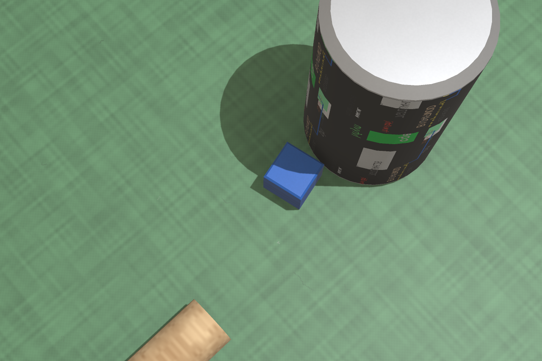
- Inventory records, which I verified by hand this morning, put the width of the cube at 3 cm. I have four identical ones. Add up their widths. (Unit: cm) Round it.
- 12 cm
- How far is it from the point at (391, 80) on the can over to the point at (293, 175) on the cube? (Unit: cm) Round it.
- 14 cm
